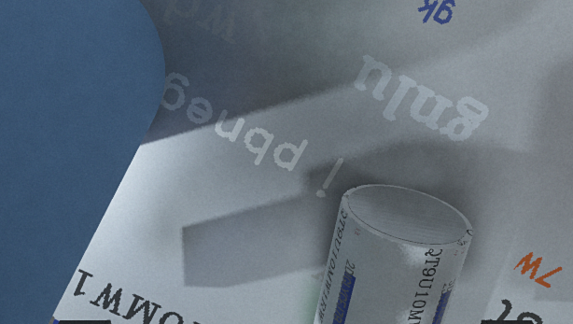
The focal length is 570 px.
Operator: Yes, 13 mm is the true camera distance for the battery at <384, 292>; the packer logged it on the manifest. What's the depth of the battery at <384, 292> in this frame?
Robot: Roughly 13 cm. The 13 mm figure must have the wrong number or unit.
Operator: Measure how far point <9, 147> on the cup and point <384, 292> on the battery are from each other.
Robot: 9.3 cm
